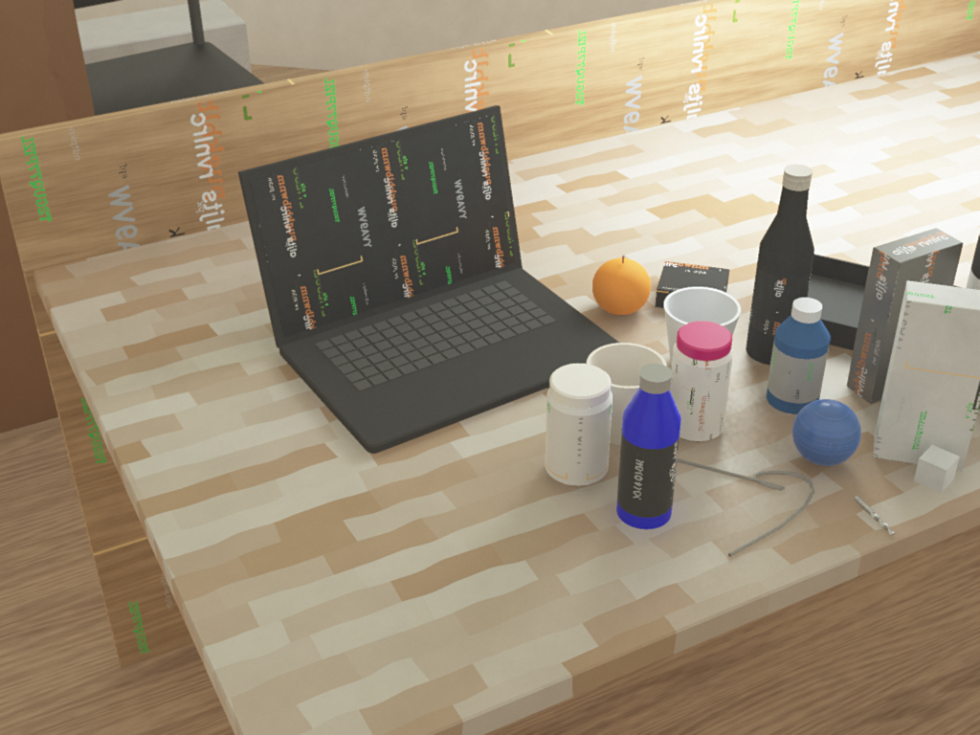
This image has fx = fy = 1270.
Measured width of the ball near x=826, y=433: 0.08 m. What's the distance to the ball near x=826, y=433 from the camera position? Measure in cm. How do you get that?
True span ≈ 8.0 cm, as given
Edge pixels: (792, 432), (860, 432)
Span in the image = 860 − 792 = 68 px
Depth = focal length × true span ÷ span in the image = 1270 × 8.0 ÷ 68 = 149.4 cm
